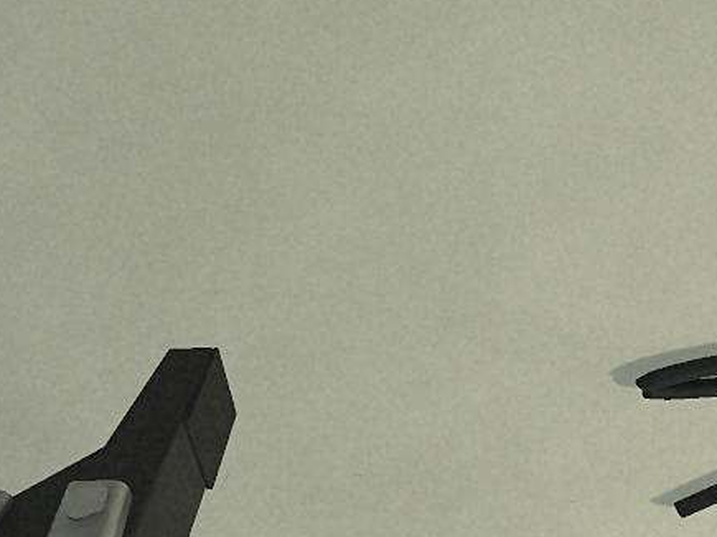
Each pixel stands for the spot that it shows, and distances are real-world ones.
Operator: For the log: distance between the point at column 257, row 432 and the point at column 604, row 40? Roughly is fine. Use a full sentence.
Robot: Measured point to point, the point at column 257, row 432 and the point at column 604, row 40 are 0.16 metres apart.
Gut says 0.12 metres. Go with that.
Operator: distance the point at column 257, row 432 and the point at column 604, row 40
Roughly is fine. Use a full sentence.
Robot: The vector from the point at column 257, row 432 to the point at column 604, row 40 has a length of 0.16 metres.
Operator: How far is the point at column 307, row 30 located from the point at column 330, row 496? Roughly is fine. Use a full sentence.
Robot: The segment joining the point at column 307, row 30 and the point at column 330, row 496 has a length of 0.16 metres.
